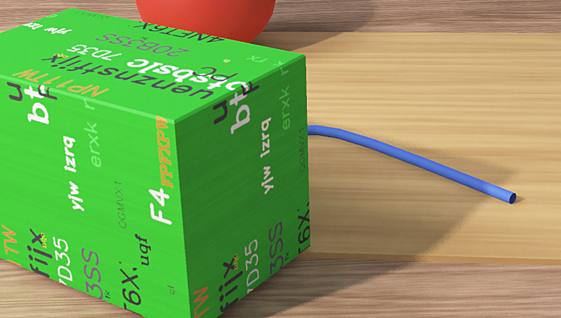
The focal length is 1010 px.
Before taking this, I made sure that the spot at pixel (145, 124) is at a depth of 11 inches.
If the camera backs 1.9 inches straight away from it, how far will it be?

That would be 12.9 inches.

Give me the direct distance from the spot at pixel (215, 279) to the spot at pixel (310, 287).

I get 1.5 inches.

